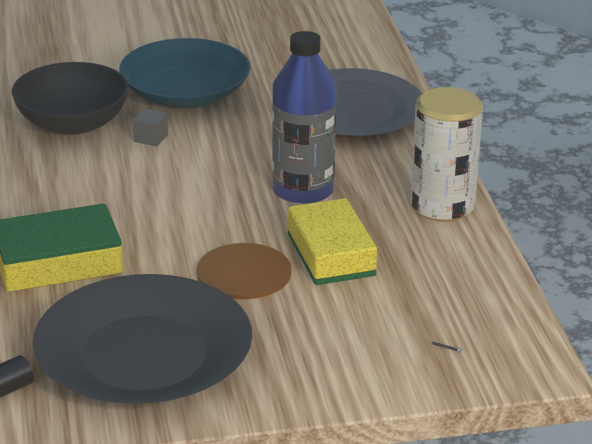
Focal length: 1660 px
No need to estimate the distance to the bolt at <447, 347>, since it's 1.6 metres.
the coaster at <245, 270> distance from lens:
1.7 metres
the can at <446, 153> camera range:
1.7 metres
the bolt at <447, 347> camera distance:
1.6 metres
